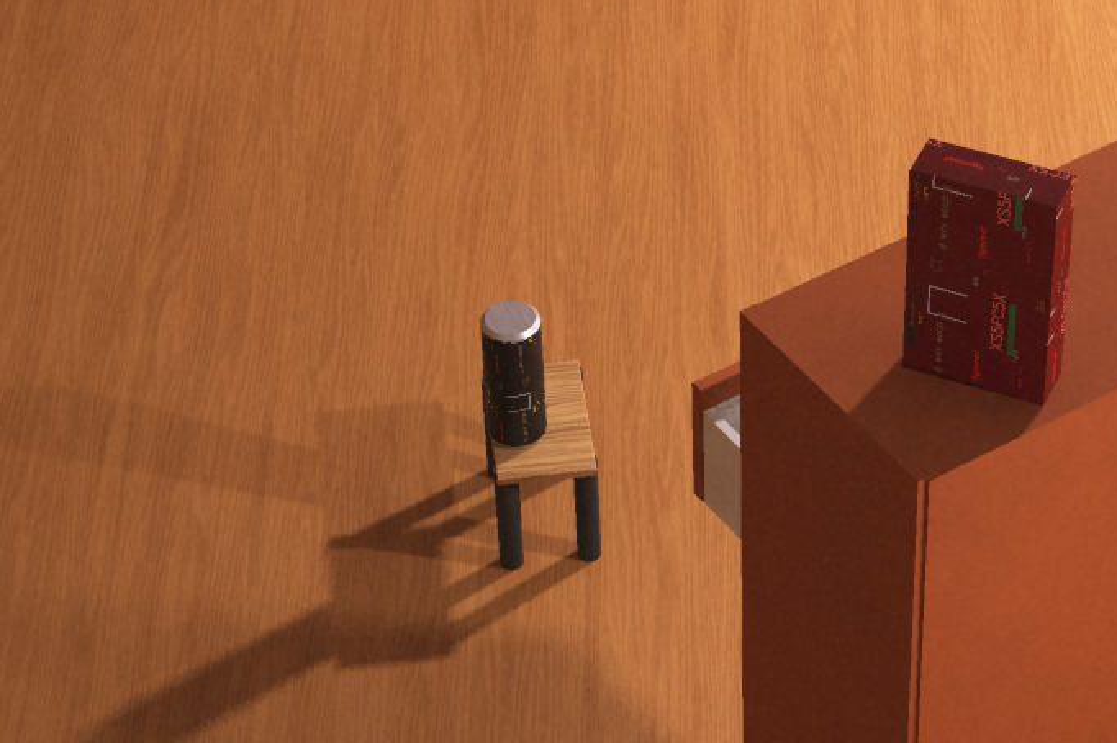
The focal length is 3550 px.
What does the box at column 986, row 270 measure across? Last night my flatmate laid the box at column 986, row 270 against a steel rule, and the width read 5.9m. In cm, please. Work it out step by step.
5.9m can't be right, so I'll go by the picture.
Depth ≈ 233.0 cm
Edges: (906, 265), (1067, 277)
Span in pixels = √((1067 - 906)² + (277 - 265)²) = 161 px
Actual span = depth × span in pixels / focal length = 233.0 × 161 / 3550 = 10.6 cm
